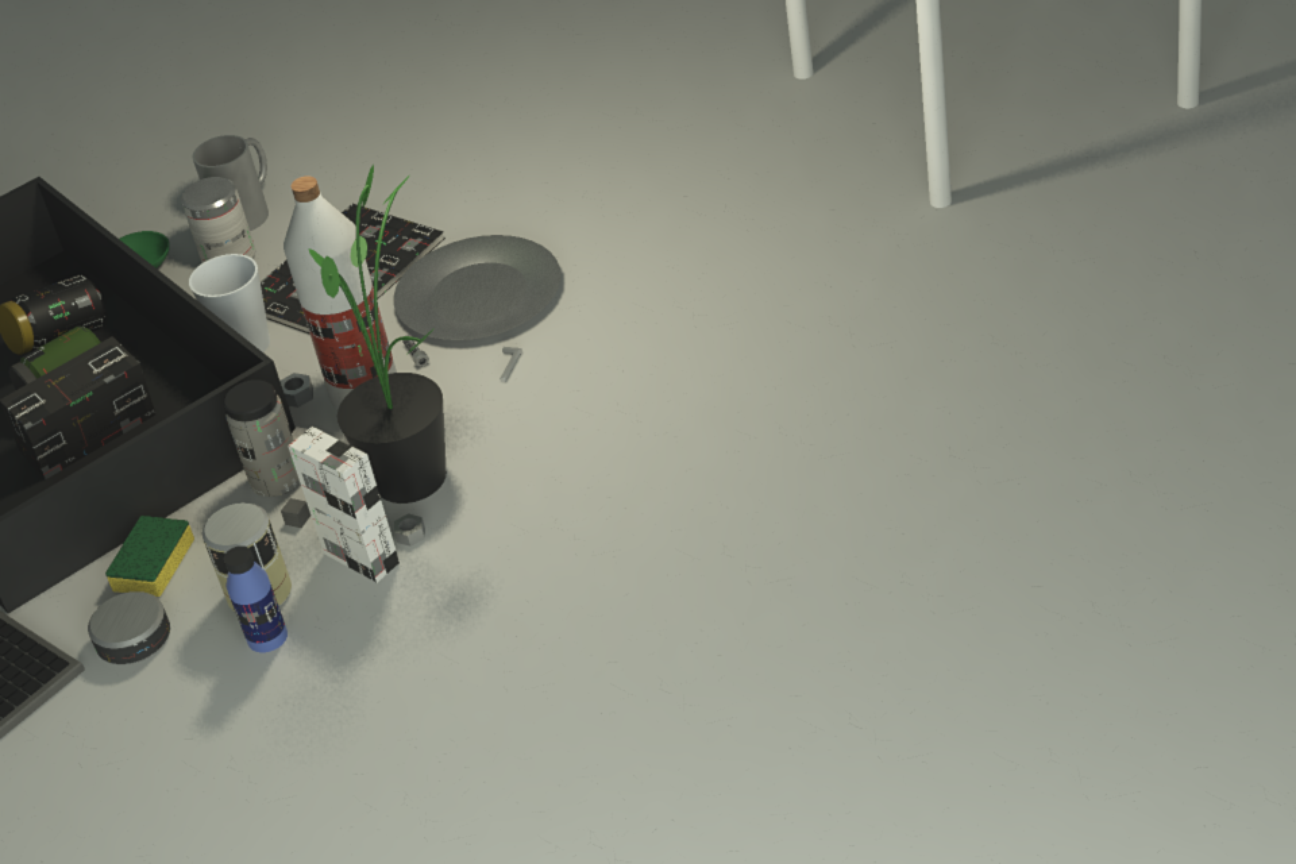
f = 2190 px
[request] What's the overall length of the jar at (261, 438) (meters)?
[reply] ~0.14 metres
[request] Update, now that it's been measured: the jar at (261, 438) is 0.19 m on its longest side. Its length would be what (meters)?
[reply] 0.19 metres
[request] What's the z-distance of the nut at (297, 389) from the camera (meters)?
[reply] ~3.6 metres
